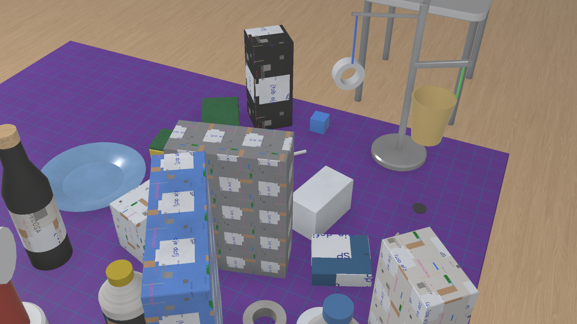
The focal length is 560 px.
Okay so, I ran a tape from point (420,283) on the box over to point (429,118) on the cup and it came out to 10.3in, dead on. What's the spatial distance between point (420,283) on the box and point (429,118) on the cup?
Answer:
10.3in.
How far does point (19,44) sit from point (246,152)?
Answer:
Roughly 71.9in.
